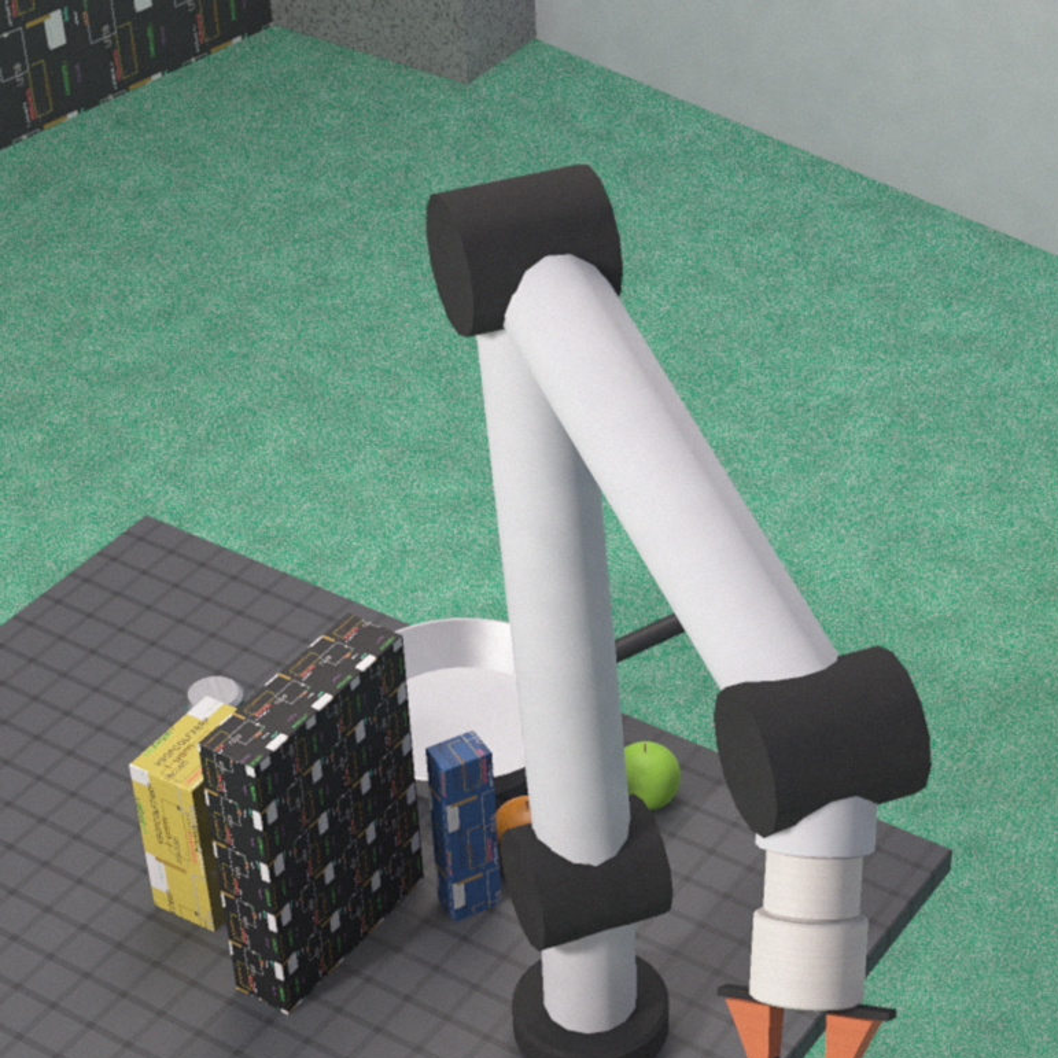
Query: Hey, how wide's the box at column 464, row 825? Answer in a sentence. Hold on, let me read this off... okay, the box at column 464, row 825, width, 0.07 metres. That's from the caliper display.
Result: The width of the box at column 464, row 825 is 0.07 metres.
